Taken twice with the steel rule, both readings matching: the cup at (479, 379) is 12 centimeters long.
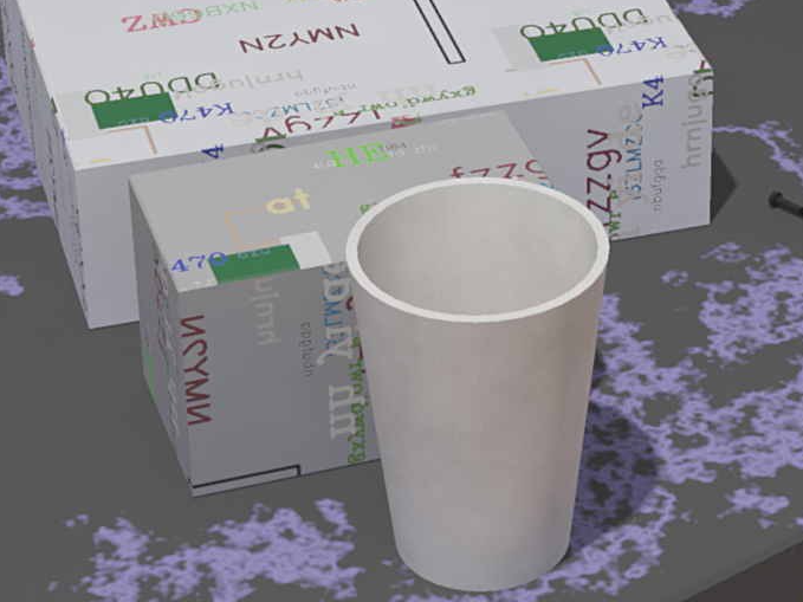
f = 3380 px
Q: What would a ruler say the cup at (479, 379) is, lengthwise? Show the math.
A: Actual size = 12.0 cm (from the question)
No estimate is needed, so the answer is 12.0 cm.
